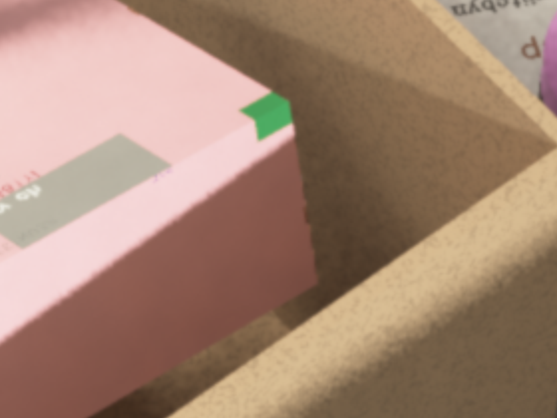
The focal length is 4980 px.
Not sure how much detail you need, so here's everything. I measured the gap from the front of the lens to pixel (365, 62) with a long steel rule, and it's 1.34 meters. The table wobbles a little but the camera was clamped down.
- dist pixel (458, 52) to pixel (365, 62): 0.06 meters
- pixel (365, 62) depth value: 1.34 meters
